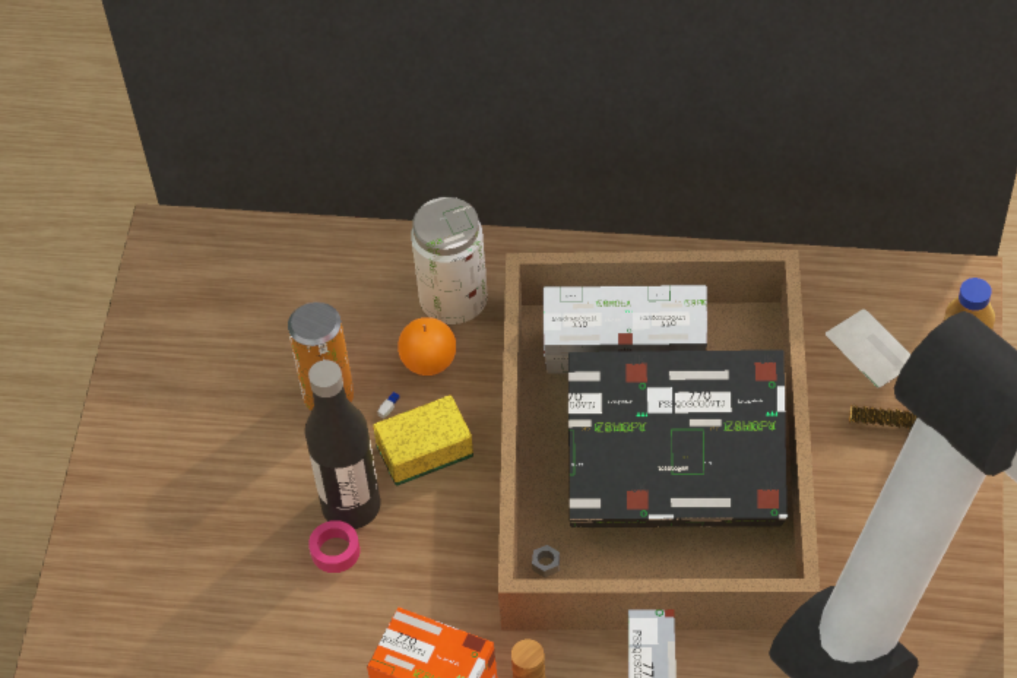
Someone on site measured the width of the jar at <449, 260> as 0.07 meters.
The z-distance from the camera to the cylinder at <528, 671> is 2.04 meters.
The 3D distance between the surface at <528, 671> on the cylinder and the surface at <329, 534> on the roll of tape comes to 0.28 meters.
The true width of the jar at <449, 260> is 0.07 meters.
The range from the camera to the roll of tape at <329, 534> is 2.2 meters.
